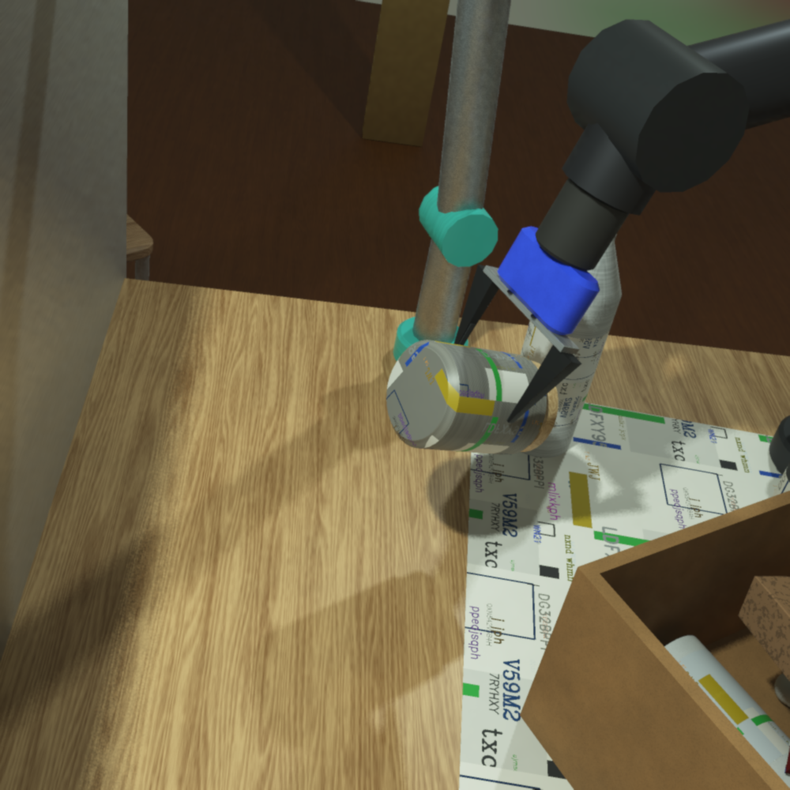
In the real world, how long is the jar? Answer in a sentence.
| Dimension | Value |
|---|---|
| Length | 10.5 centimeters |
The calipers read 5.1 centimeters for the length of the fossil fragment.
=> The overall length of the jar works out to 10.5 centimeters.
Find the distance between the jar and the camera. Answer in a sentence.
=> The depth at the jar is 58.4 centimeters.
